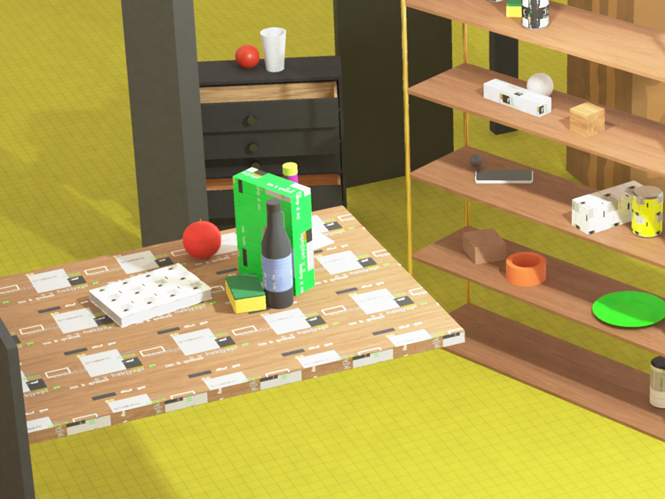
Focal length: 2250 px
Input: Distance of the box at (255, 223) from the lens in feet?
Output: around 15.4 ft
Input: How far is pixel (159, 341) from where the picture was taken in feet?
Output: around 14.9 ft
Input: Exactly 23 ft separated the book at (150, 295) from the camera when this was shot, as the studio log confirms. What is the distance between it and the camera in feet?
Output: 23 ft
